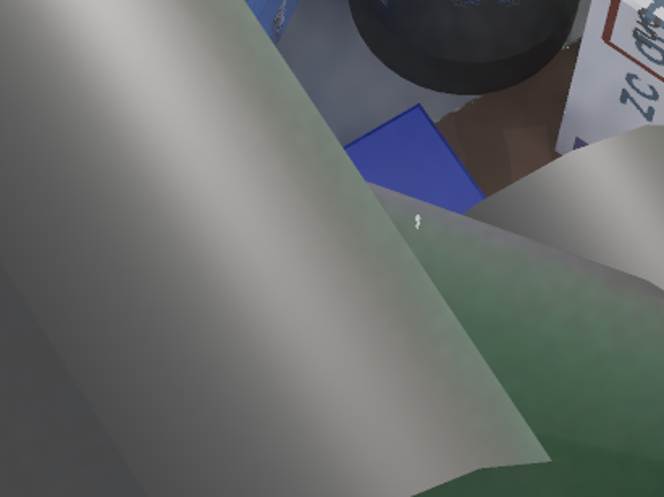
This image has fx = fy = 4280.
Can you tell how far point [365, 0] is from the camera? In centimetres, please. Roughly 78.4 centimeters
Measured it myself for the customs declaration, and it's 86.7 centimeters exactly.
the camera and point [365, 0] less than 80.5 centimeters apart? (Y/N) N
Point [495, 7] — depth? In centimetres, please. Roughly 84 centimeters
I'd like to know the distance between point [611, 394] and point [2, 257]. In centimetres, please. Roughly 14.6 centimeters
